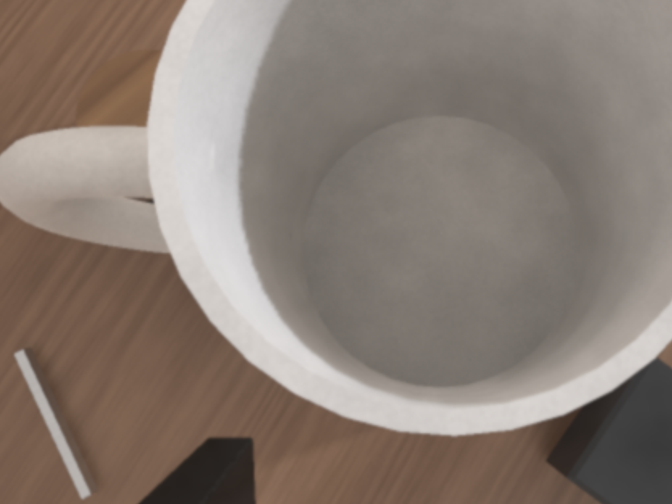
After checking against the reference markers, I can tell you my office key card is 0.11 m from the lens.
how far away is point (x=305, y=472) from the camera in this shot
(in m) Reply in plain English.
Point (x=305, y=472) is at a depth of 0.189 m.

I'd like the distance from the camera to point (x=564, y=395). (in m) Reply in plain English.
Seen from the camera, point (x=564, y=395) lies at a depth of 0.087 m.

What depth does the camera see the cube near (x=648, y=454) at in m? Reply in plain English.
Seen from the camera, the cube near (x=648, y=454) lies at a depth of 0.15 m.

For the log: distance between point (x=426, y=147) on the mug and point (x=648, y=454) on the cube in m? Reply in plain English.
The direct distance between point (x=426, y=147) on the mug and point (x=648, y=454) on the cube works out to 0.09 m.

